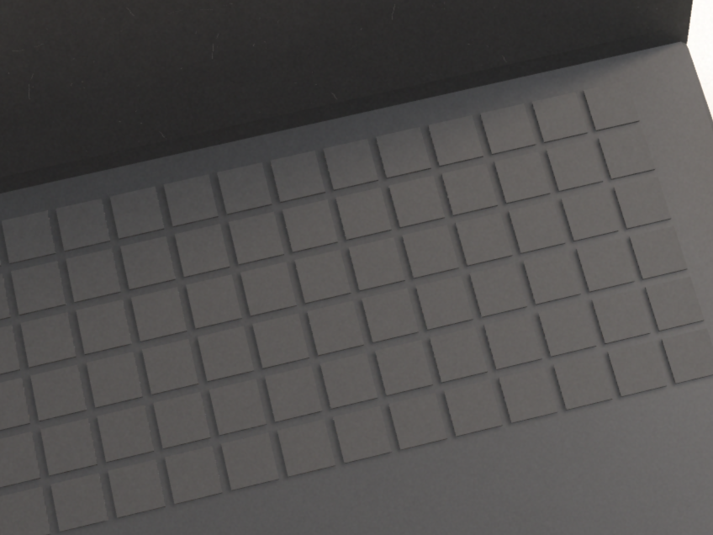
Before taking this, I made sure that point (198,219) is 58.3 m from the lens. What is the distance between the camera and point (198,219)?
It looks closer to 58.3 centimeters, so I'd double-check that 58.3 m.
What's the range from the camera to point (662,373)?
About 56.4 centimeters.
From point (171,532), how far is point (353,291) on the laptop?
About 10.2 centimeters.
